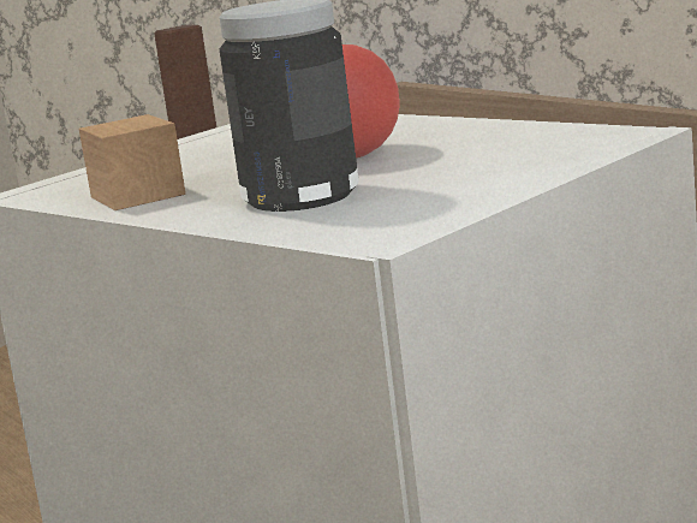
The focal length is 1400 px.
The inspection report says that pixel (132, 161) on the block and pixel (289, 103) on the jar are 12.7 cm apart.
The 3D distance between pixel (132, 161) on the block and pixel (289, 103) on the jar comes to 12.7 cm.
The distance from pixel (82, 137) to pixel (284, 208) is 16.2 cm.
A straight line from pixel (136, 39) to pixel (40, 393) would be 382.2 cm long.
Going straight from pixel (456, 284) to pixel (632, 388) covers 19.4 cm.
